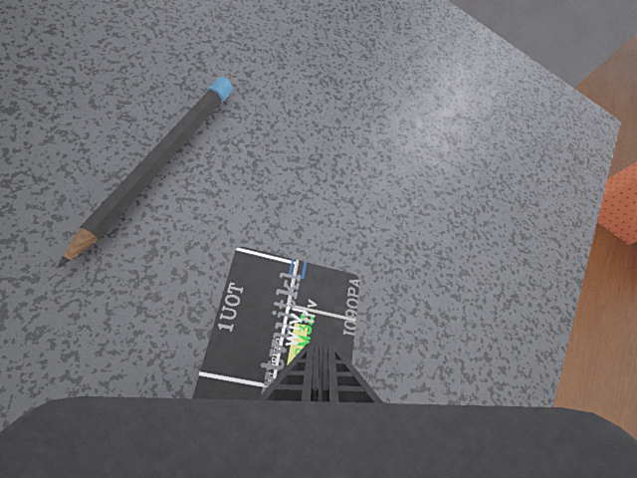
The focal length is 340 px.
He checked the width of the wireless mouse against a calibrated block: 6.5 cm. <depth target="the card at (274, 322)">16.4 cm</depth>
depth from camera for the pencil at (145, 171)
~17 cm.

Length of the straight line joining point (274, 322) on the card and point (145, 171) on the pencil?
~9.7 cm.

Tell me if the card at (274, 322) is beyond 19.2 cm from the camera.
No.

